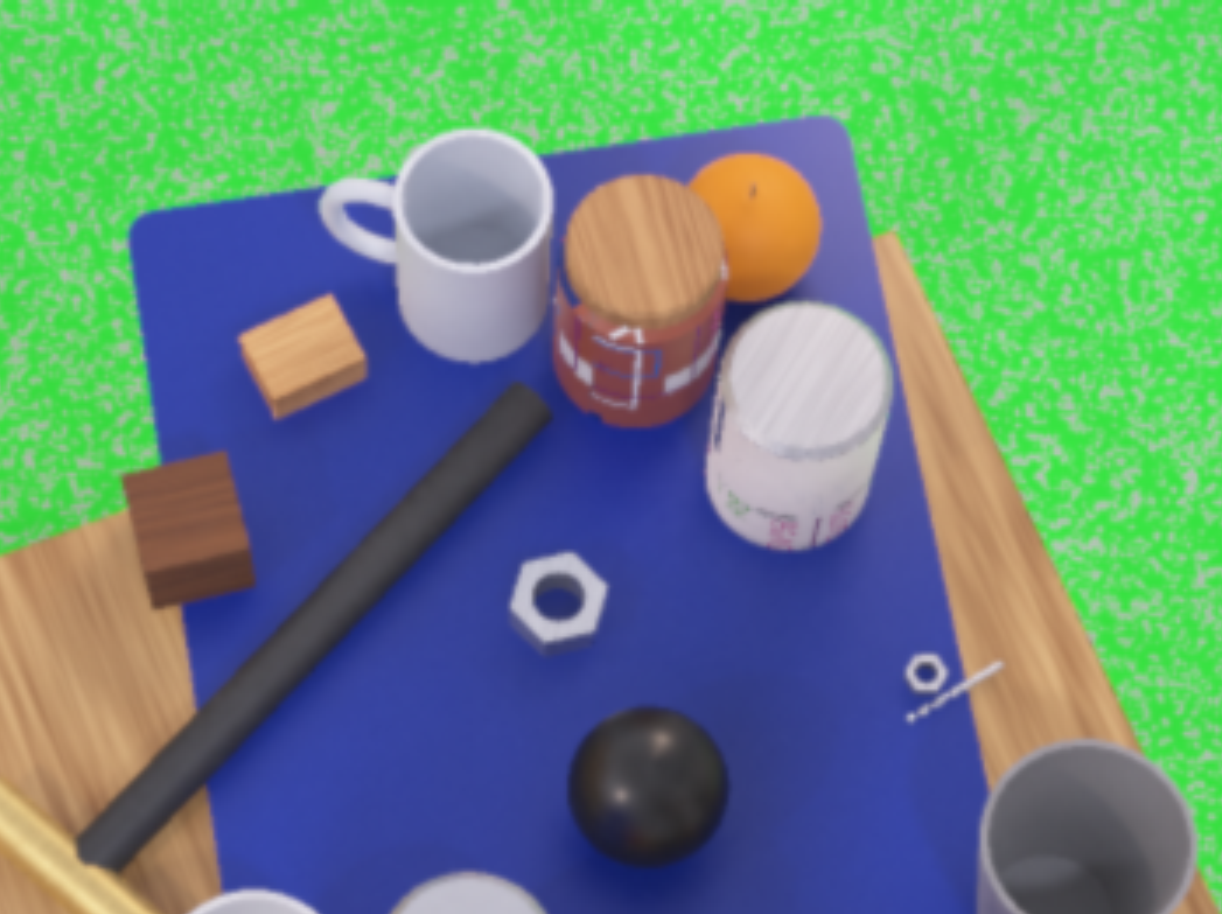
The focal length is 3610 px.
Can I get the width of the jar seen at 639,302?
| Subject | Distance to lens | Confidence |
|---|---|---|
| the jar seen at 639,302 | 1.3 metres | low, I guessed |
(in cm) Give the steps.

Distance ~ 156.4 cm
Edge pixels: (559, 296), (723, 305)
Size in the image = sqrt((723 - 559)**2 + (305 - 296)**2) = 164 px
Physical size = distance * size in the image / focal length = 156.4 * 164 / 3610 = 7.1 cm
